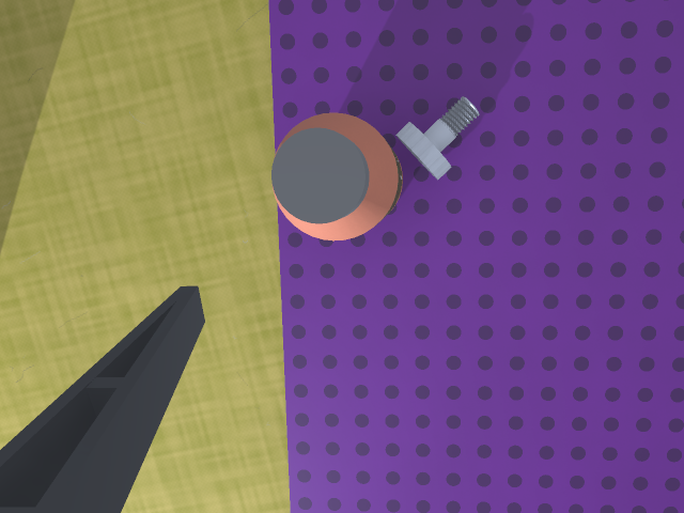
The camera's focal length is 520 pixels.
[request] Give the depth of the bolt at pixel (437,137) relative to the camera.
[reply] 23.5 cm
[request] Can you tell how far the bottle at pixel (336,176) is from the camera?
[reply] 16.5 cm
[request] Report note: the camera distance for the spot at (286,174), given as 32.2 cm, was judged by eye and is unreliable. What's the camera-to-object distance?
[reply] 16.7 cm
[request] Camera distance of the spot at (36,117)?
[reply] 28.5 cm
